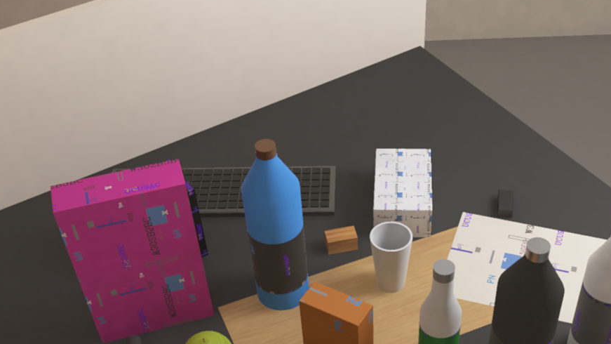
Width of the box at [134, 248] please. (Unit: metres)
0.2 metres
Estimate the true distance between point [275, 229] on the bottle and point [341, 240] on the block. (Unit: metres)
0.2 metres
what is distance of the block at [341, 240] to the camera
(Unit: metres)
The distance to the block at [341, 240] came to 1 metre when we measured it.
1 metre
